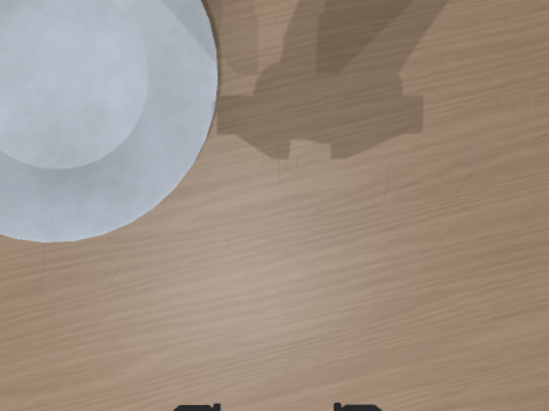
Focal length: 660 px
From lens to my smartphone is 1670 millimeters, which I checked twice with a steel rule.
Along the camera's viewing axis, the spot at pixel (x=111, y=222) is 377 millimeters out.
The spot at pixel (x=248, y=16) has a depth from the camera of 386 millimeters.
